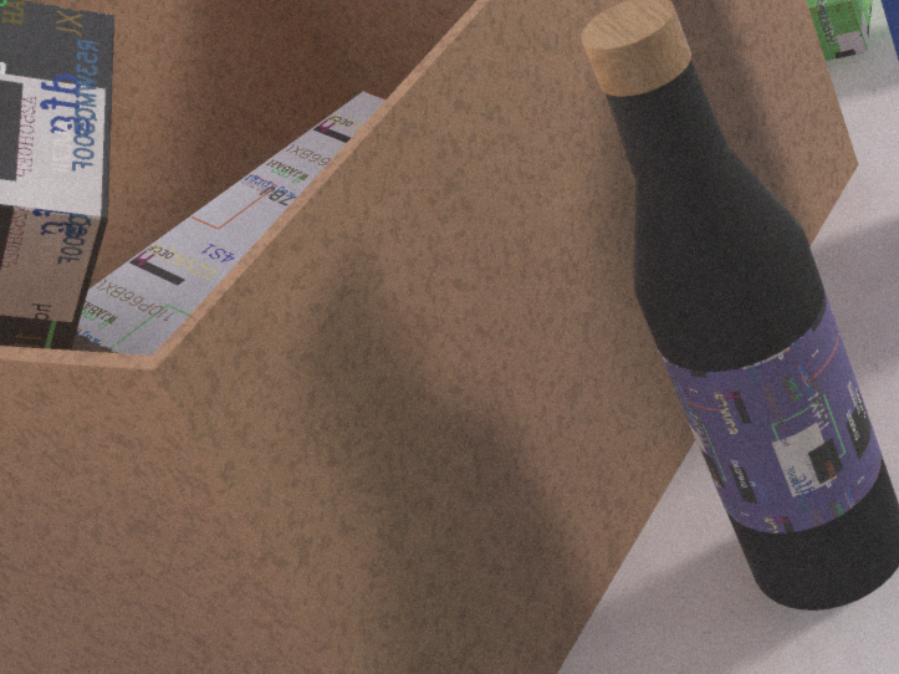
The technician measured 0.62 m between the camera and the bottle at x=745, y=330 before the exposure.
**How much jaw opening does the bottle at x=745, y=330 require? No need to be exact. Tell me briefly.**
0.06 m wide.

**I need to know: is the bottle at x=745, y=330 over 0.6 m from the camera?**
Yes.

